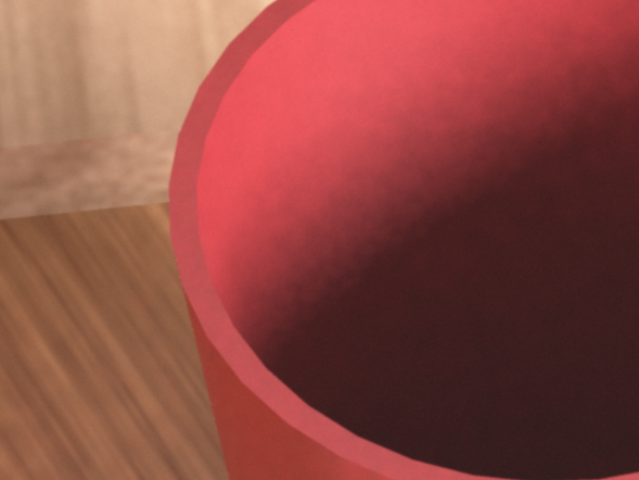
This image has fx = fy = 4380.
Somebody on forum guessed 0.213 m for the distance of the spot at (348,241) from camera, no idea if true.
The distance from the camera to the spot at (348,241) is 0.509 m.
